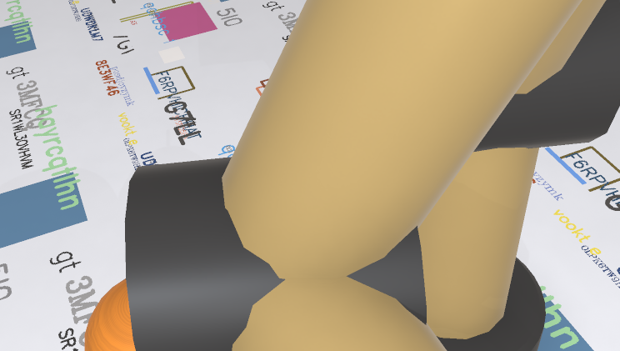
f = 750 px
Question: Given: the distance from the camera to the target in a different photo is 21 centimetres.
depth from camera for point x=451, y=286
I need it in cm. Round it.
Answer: 39 centimetres

